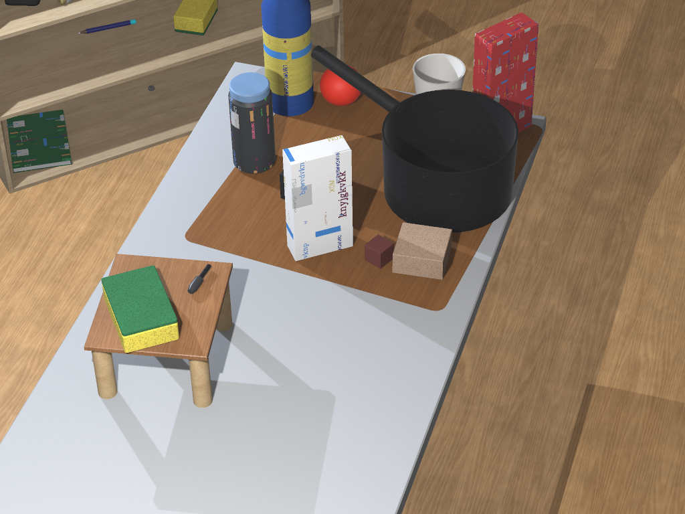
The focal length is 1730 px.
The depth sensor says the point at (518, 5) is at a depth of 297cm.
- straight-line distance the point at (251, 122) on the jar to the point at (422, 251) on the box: 24cm
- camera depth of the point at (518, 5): 297cm
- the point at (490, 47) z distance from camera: 187cm
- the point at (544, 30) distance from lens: 291cm
